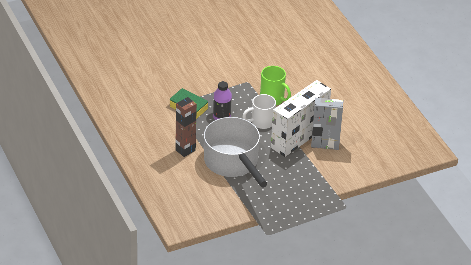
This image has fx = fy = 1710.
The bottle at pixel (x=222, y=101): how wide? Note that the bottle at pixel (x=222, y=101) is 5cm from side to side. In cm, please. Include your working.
Actual span = 5.0 cm (given)
So the width is 5.0 cm.
